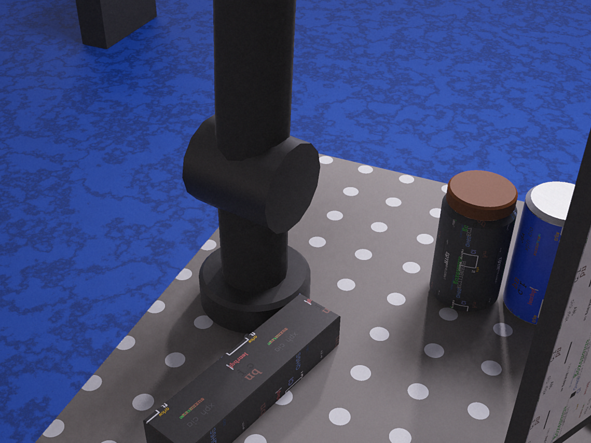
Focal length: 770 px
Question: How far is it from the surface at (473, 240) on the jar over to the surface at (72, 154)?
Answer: 175.1 cm.

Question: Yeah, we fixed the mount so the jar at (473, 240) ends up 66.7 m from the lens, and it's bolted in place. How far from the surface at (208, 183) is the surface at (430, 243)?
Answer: 28.2 cm.

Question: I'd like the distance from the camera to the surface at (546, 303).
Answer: 38.7 cm.

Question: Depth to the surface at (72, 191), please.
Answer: 206.2 cm.

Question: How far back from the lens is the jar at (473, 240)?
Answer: About 66.7 cm, going by the photo. Is 66.7 m a typo?

